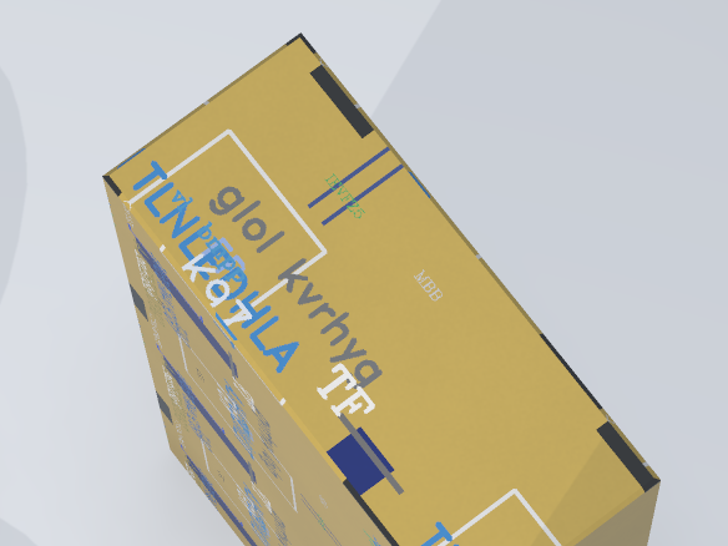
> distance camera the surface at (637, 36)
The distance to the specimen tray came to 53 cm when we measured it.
The surface at (637, 36) sits about 89.2 cm away.
